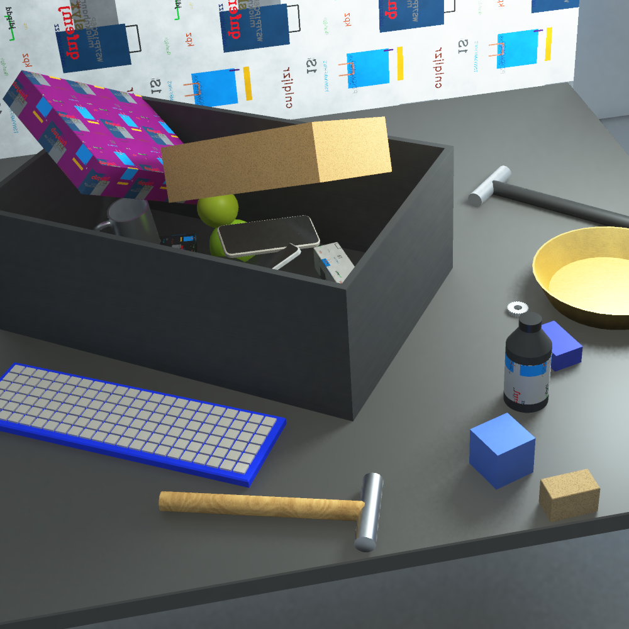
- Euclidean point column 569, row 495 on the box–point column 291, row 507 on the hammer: 0.34 m.
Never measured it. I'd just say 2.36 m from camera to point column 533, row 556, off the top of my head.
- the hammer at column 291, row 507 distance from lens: 1.48 m.
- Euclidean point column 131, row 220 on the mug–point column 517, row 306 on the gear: 0.62 m.
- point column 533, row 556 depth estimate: 2.24 m.
